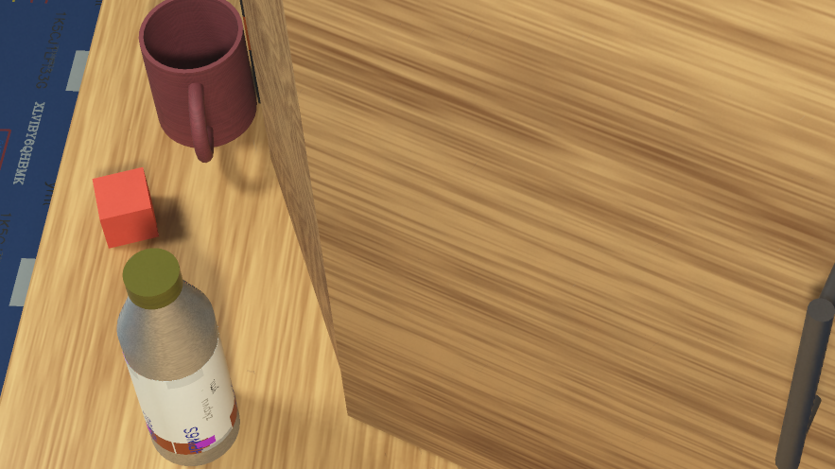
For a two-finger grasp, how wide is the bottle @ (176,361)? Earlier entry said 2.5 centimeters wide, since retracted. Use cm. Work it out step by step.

Distance: about 104.8 cm
Edges: (128, 371), (220, 342)
Size in the image = sqrt((220 - 128)^2 + (371 - 342)^2) = 96 px
Focal length: about 1920 px
Physical size = distance * size in the image / focal length = 104.8 * 96 / 1920 = 5.2 cm
